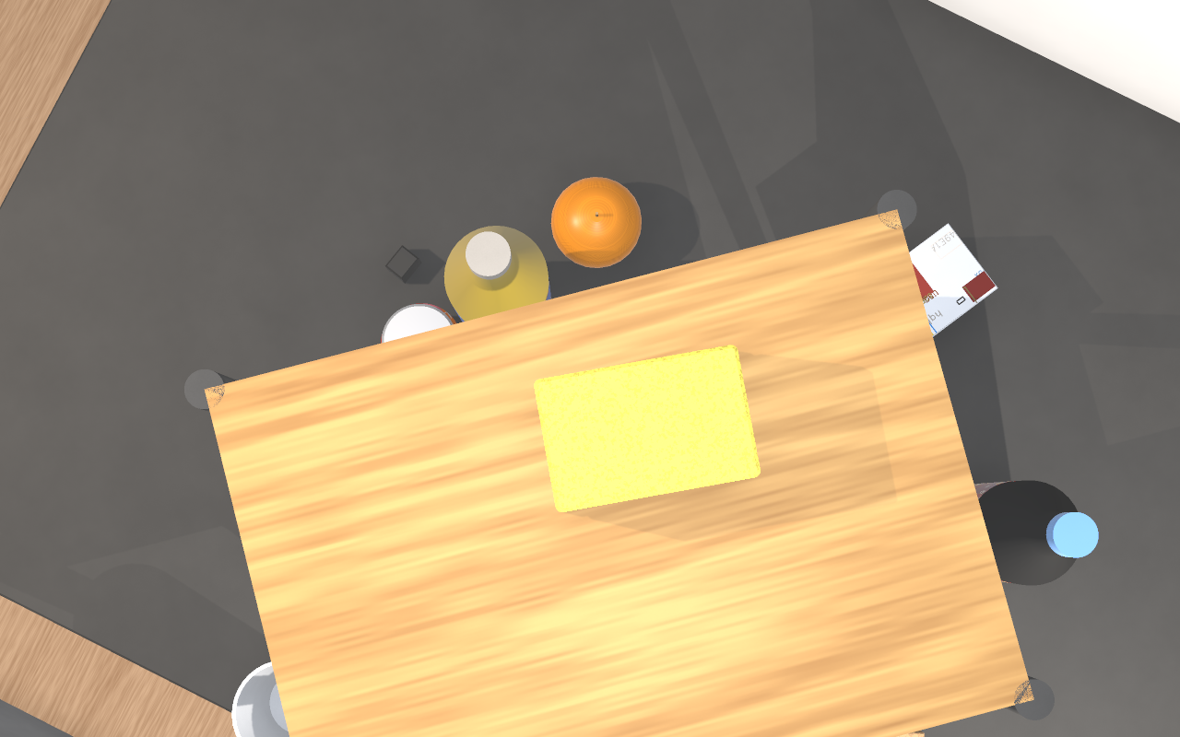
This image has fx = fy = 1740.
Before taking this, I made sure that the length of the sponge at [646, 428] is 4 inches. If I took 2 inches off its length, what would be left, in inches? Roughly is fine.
2

